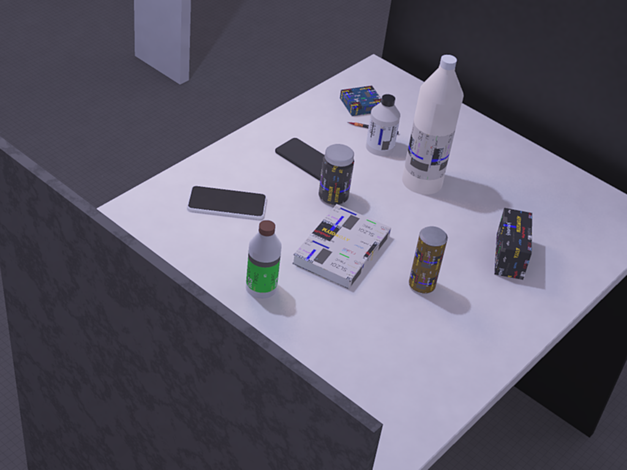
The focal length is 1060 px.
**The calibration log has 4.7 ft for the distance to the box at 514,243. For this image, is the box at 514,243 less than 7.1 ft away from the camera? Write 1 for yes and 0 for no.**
1

